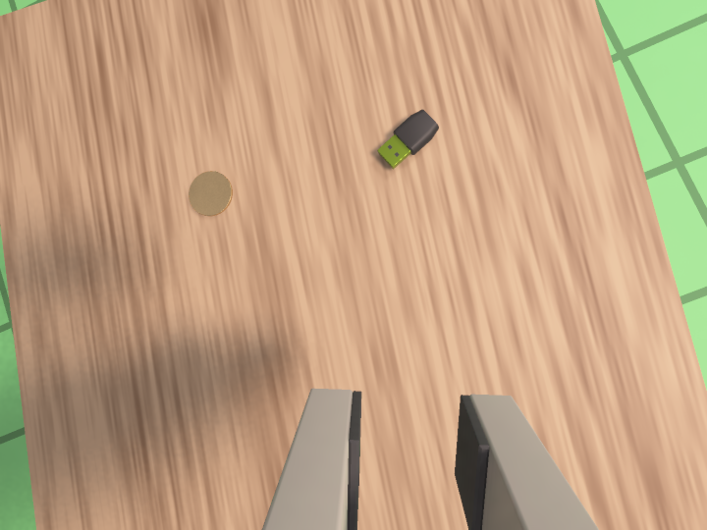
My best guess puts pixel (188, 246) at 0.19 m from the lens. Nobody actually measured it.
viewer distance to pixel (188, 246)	0.26 m
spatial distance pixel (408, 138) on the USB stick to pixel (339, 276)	0.08 m
